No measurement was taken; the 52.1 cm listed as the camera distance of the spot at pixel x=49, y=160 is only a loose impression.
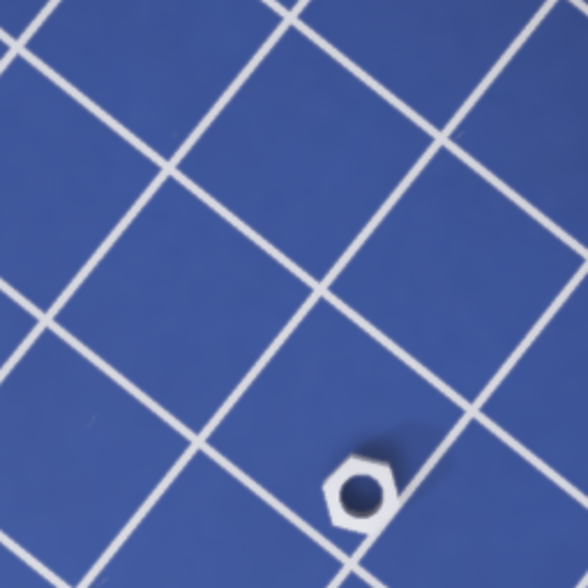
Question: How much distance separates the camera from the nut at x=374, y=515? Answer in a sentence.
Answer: The camera sees the nut at x=374, y=515 at a depth of 29.8 cm.

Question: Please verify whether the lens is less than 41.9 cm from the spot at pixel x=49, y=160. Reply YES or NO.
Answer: YES

